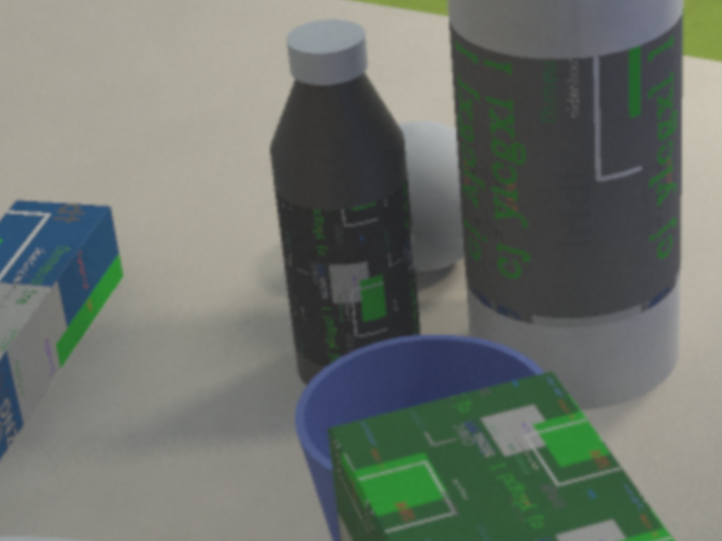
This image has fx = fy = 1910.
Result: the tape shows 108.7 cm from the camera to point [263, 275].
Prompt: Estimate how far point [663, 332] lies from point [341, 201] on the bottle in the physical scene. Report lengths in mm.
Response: ~176 mm.

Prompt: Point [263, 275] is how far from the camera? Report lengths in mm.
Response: 1087 mm.

